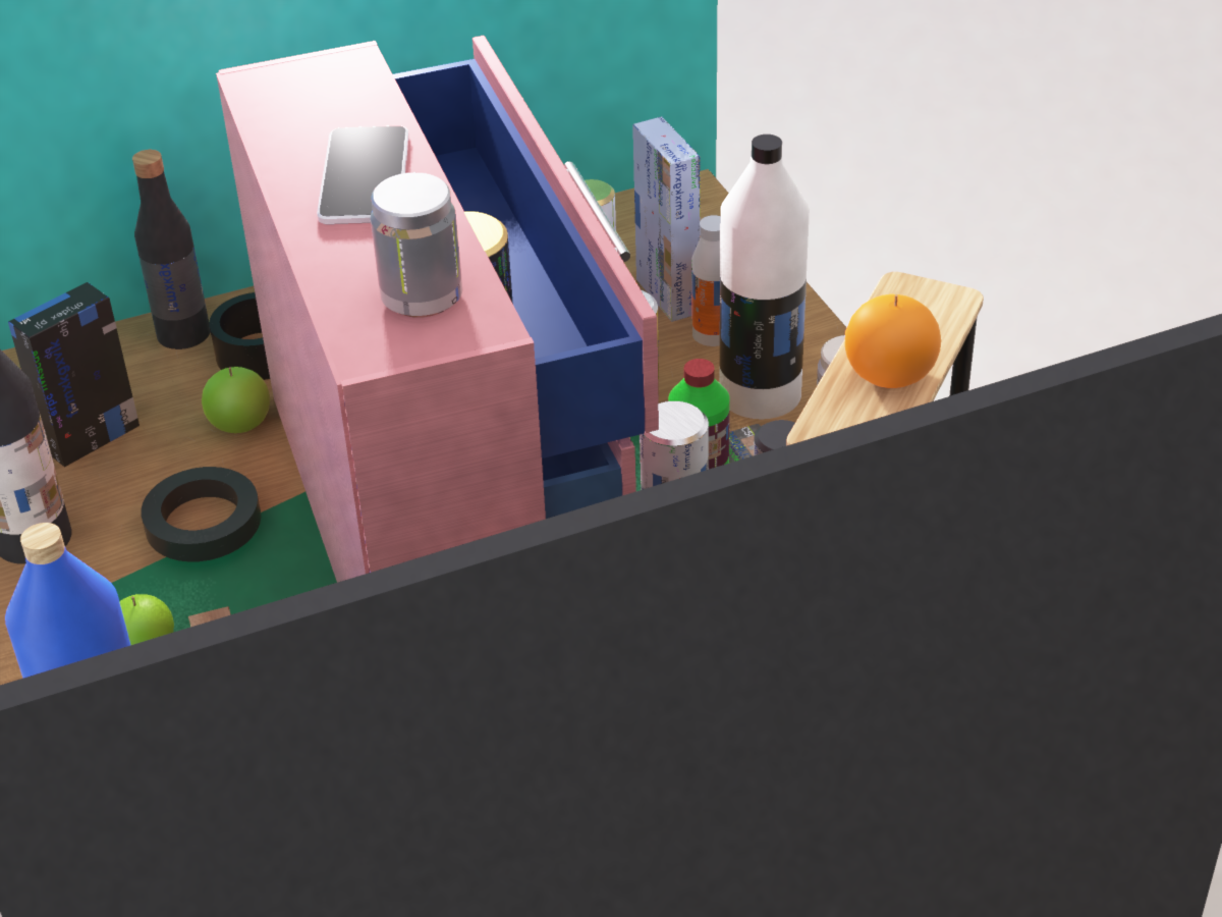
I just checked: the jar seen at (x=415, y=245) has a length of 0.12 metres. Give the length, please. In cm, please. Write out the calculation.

True size = 12.0 cm (given)
So the length is 12.0 cm.
